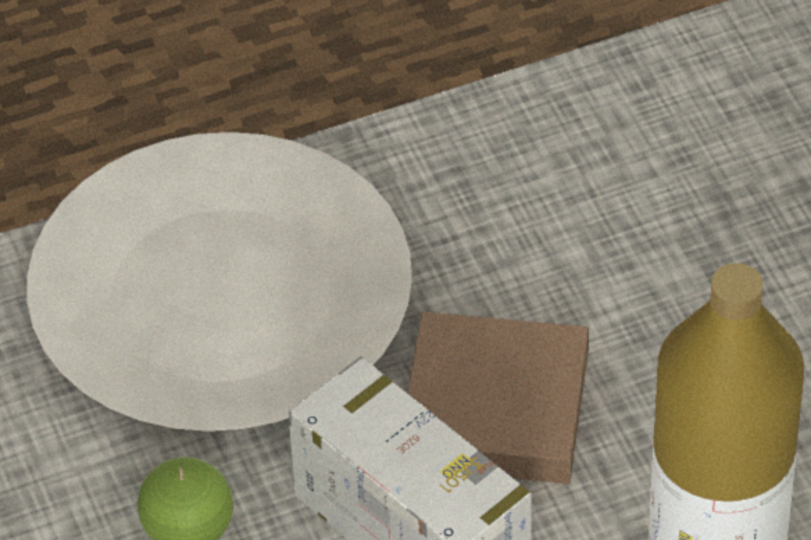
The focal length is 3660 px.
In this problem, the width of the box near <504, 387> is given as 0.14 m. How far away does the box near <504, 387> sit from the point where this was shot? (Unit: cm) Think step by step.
Real span = 14.0 cm (given)
Edge pixels: (410, 383), (580, 406)
Span in pixels = √((580 - 410)² + (406 - 383)²) = 172 px
Distance = focal length · real span / span in pixels = 3660 · 14.0 / 172 = 297.9 cm
